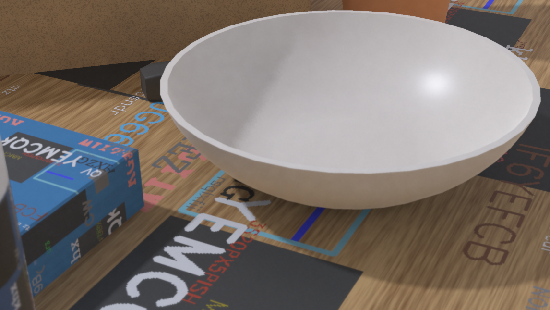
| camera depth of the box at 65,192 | 30 cm |
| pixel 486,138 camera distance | 35 cm |
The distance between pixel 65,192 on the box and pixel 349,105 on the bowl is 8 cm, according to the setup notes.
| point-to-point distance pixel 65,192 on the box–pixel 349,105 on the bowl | 8 cm |
